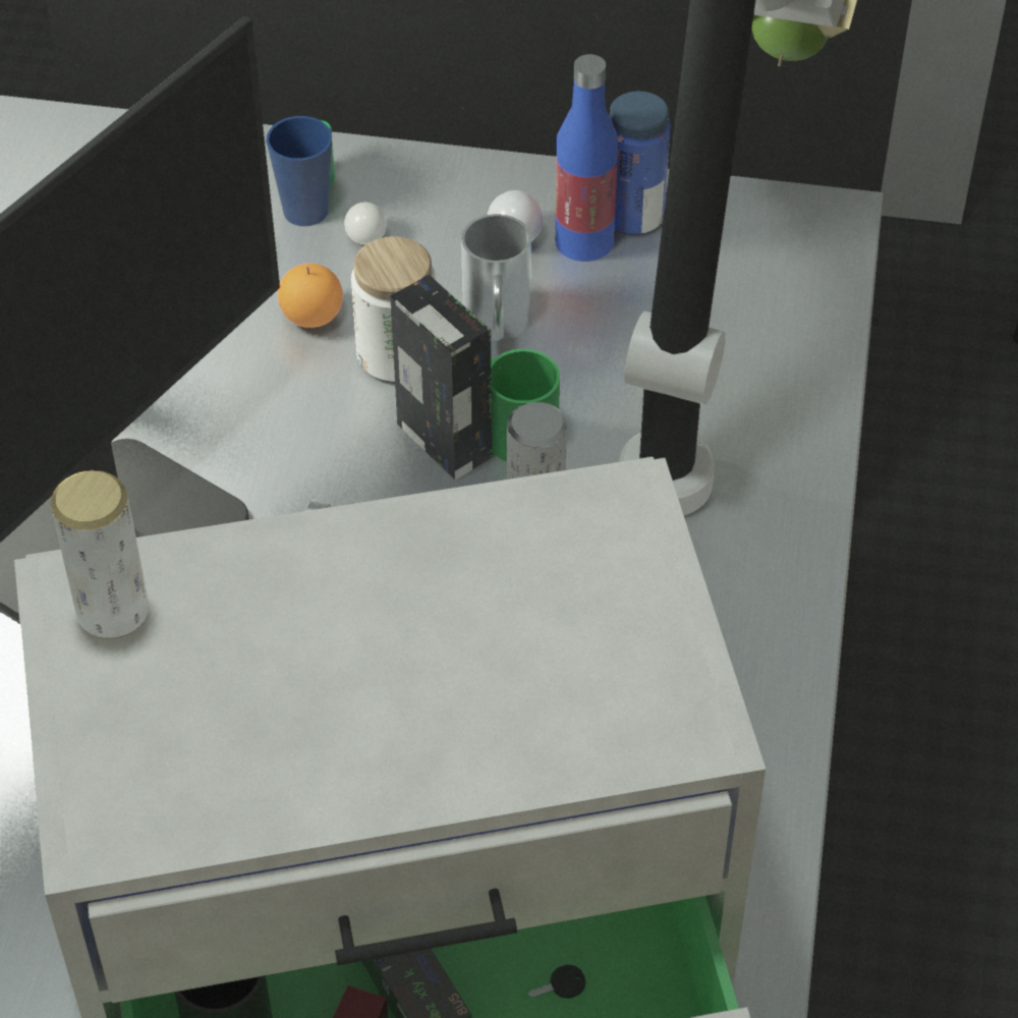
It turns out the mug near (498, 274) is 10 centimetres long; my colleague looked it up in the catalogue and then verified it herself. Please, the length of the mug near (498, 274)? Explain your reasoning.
Physical size ≈ 10.0 cm (from the question)
Answer: 10.0 cm
